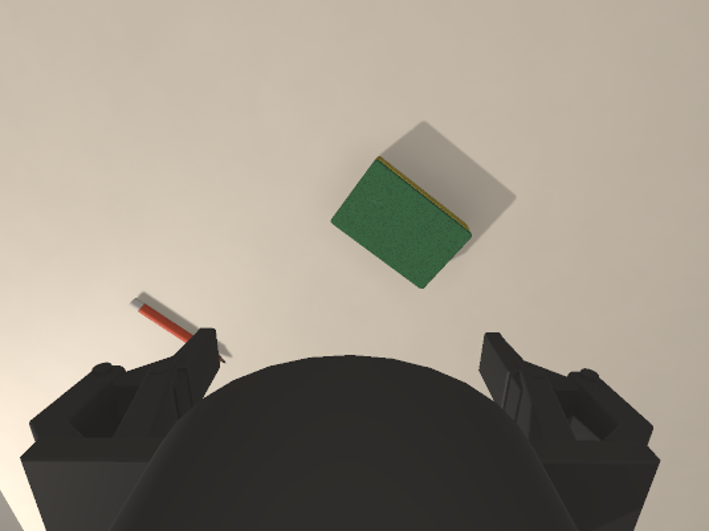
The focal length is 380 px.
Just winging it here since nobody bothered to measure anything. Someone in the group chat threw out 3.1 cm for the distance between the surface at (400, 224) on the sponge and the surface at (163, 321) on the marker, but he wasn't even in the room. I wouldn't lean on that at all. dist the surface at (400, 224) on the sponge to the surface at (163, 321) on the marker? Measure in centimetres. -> 30.5 cm
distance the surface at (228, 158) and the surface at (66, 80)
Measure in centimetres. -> 16.7 cm
